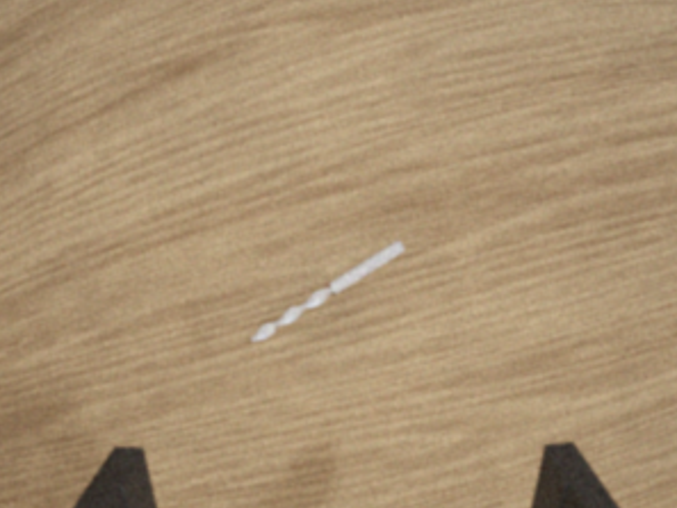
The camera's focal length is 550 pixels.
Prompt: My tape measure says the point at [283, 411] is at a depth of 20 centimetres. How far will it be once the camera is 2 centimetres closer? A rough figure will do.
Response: That would be 18 centimetres.

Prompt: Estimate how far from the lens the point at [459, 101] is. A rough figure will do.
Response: Seen from the camera, the point at [459, 101] lies at a depth of 17 centimetres.

